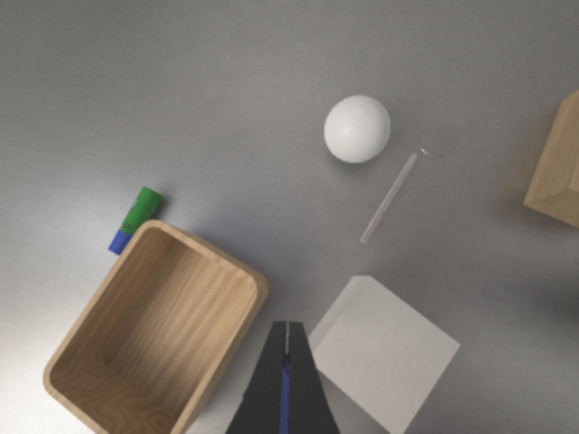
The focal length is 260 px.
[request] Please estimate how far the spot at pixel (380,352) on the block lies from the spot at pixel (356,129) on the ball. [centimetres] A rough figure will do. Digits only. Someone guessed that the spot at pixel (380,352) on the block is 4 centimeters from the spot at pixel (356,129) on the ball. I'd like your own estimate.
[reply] 12
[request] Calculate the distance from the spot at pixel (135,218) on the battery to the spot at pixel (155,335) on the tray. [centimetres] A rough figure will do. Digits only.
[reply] 8
